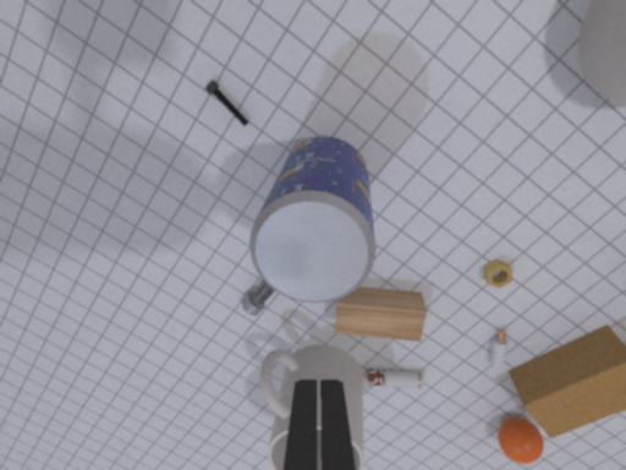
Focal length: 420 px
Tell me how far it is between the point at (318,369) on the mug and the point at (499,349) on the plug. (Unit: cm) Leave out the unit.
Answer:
16
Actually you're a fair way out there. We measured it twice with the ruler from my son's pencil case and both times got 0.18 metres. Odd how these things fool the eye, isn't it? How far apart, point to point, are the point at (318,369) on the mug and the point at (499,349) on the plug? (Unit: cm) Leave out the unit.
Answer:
18
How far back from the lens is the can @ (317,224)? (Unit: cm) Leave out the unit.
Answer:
23.2
